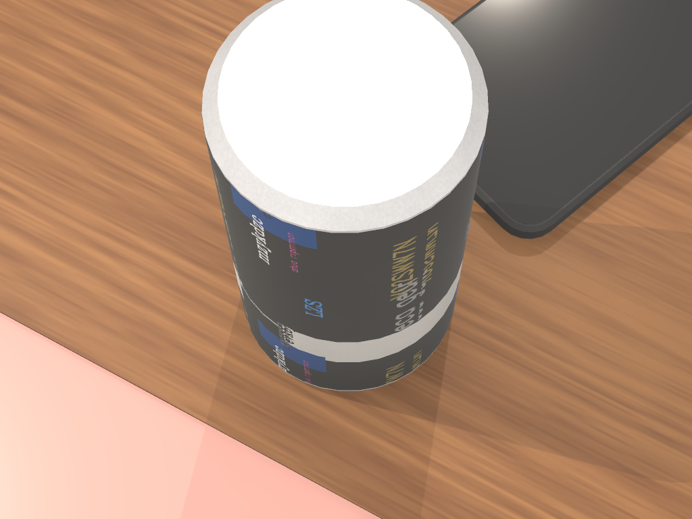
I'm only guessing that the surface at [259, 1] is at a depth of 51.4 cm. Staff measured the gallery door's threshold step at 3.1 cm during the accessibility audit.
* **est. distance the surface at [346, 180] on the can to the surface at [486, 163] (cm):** 13.8
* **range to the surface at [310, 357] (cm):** 36.6
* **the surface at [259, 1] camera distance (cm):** 45
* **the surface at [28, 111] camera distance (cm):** 43.3
